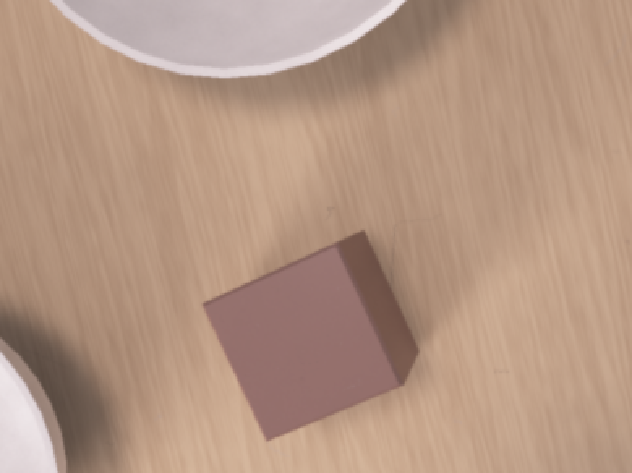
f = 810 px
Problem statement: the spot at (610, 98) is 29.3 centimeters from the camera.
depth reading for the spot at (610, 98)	29.3 centimeters.
